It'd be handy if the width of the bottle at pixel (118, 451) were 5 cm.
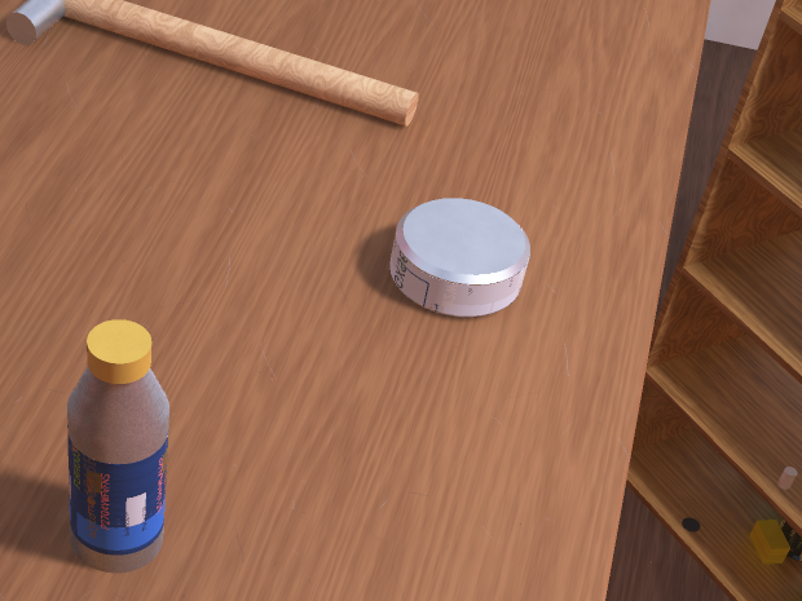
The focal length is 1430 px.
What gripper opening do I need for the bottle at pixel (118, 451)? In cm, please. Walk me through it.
Depth: about 69.2 cm
Edges: (69, 446), (167, 446)
Apparent size = 167 - 69 = 98 px
Real size = depth * apparent size / focal length = 69.2 * 98 / 1430 = 4.7 cm
